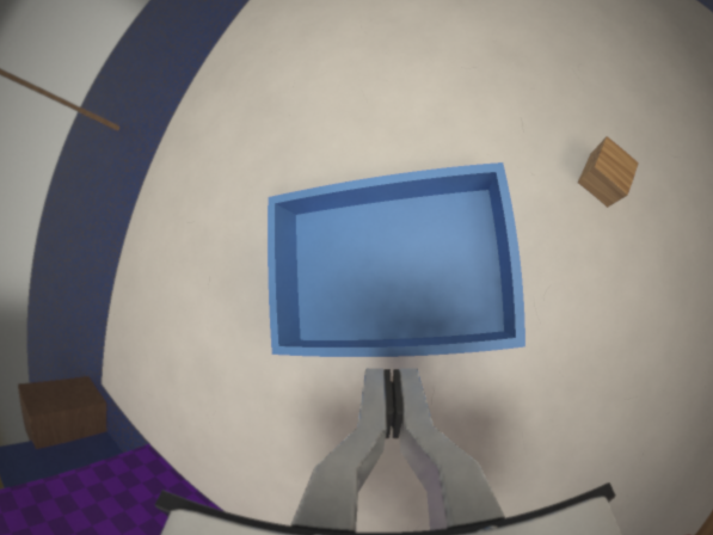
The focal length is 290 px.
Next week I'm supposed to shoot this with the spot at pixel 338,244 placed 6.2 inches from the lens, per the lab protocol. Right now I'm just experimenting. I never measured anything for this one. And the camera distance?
approximately 8.3 inches
